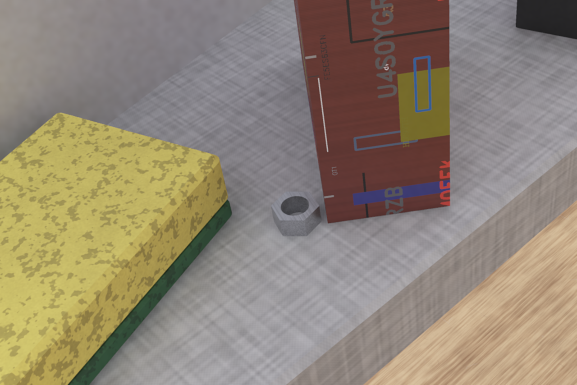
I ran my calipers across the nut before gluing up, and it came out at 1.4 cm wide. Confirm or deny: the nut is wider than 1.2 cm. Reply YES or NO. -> YES
